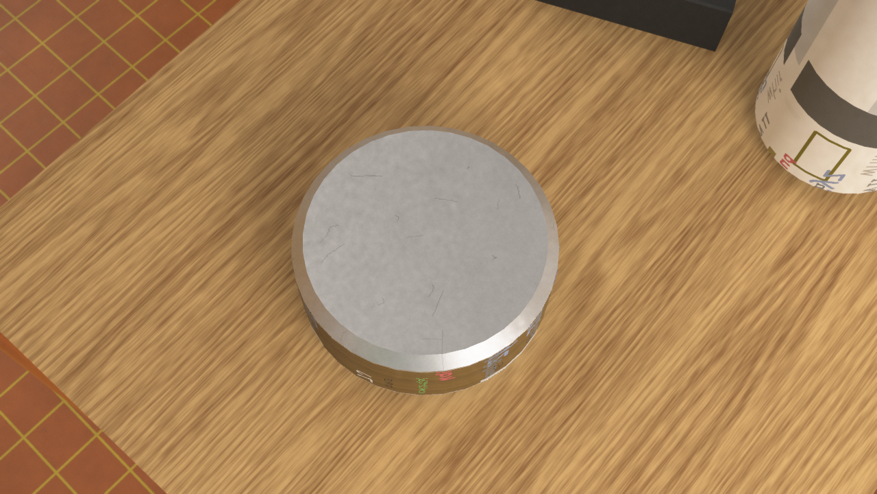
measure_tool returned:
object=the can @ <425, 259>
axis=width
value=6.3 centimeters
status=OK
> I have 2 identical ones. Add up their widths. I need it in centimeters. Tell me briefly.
That comes to 12.6 centimeters.
